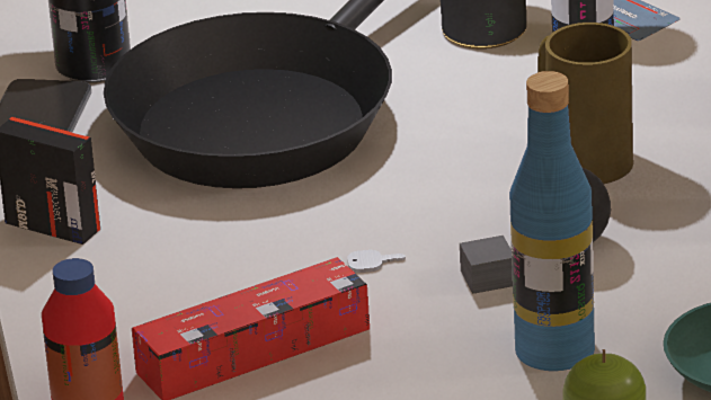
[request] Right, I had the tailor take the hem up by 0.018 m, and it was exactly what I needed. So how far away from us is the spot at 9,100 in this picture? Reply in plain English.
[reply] 3.1 m, roughly.
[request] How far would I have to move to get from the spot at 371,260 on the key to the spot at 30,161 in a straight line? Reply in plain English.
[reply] About 0.3 m, straight-line.
